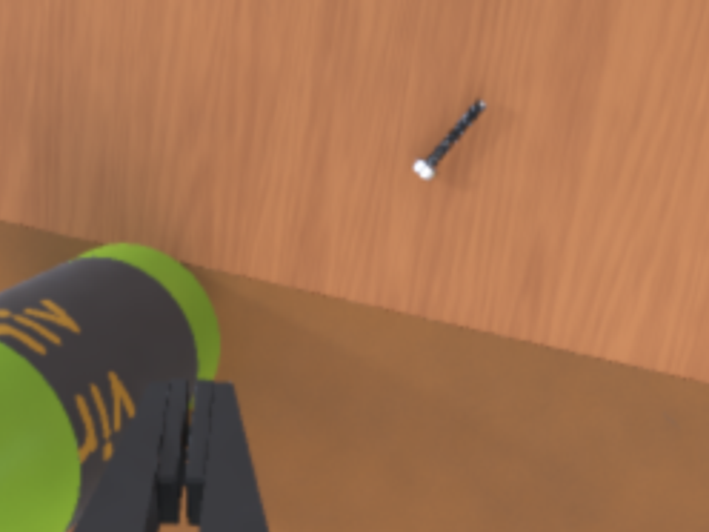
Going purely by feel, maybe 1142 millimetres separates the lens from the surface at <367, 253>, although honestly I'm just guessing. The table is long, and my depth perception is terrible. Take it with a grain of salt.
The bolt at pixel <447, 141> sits 212 millimetres from the camera.
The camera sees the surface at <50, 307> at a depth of 187 millimetres.
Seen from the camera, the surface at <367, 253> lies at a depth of 226 millimetres.
